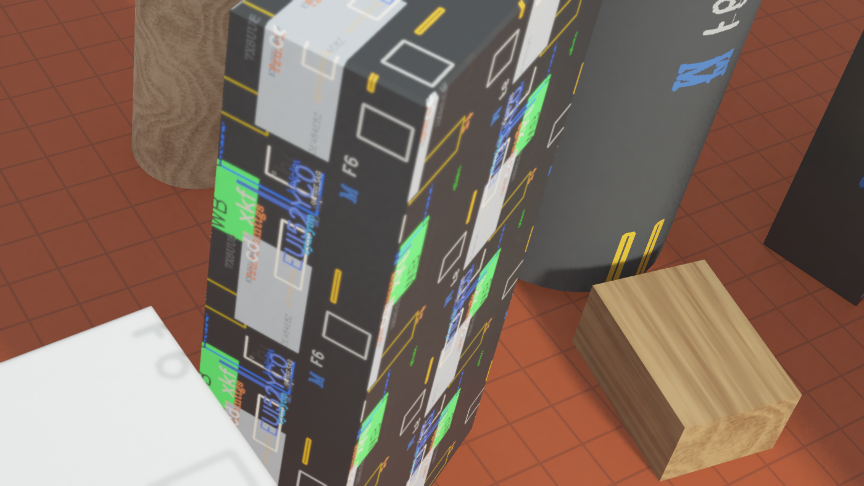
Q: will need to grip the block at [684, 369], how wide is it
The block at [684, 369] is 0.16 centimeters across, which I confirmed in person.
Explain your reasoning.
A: 0.16 centimeters can't be right, so I'll go by the picture.
Distance ~ 42.8 cm
Opposite edges: (614, 408), (750, 324)
Span in pixels = sqrt((750 - 614)**2 + (408 - 324)**2) = 160 px
Focal length ~ 1470 px
Real span = distance * span in pixels / focal length = 42.8 * 160 / 1470 = 4.7 cm
